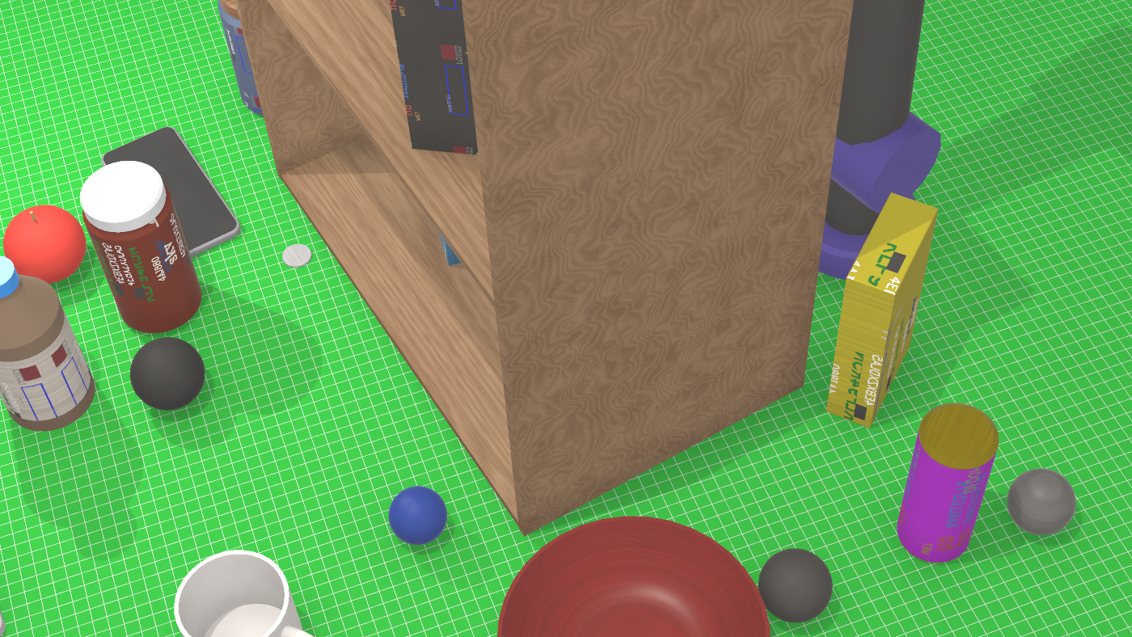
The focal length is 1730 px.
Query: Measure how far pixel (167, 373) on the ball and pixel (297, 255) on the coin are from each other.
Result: Approx. 0.18 metres.
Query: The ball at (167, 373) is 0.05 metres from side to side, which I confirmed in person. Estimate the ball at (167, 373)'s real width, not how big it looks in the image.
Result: 0.05 metres.
